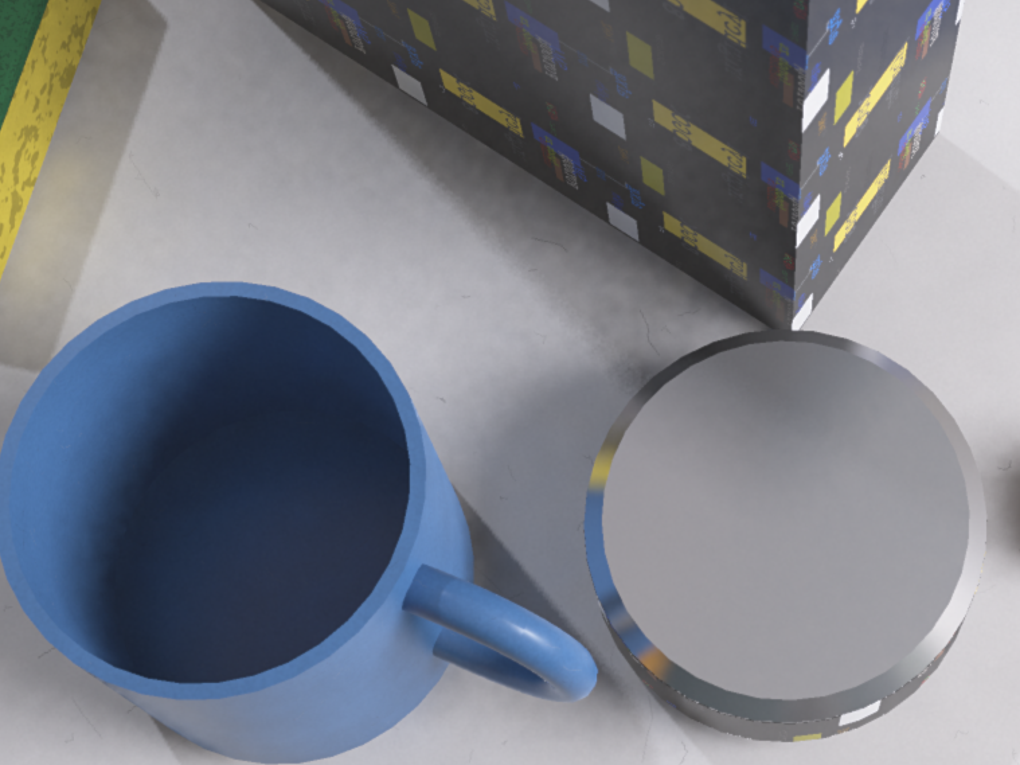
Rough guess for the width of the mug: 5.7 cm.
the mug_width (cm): 7.4
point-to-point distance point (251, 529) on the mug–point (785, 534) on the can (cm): 12.2
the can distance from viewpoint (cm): 50.2
